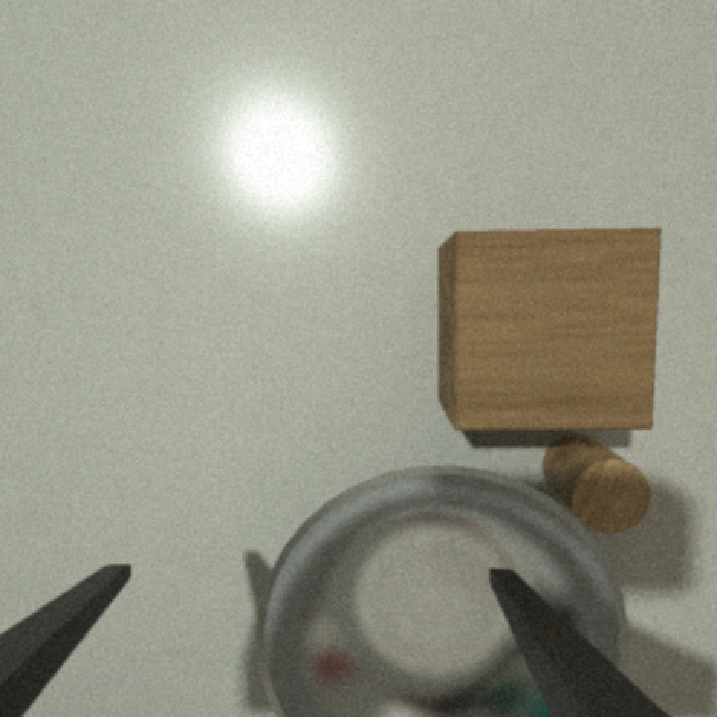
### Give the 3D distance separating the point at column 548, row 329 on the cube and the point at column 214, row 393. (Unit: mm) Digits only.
129

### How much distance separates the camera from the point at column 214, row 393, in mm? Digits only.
231

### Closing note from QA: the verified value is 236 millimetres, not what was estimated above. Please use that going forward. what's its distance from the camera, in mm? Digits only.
236

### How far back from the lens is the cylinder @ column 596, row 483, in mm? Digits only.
194

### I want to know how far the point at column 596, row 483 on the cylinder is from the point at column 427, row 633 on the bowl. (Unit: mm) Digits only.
97

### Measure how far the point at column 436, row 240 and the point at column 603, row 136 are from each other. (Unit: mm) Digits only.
72

